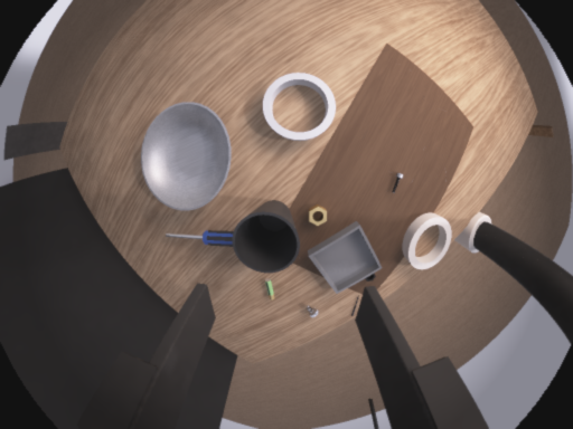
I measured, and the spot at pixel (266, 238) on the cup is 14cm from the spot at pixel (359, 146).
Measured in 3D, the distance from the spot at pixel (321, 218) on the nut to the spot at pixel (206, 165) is 14.1cm.
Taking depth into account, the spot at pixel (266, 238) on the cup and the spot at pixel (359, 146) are 14cm apart.
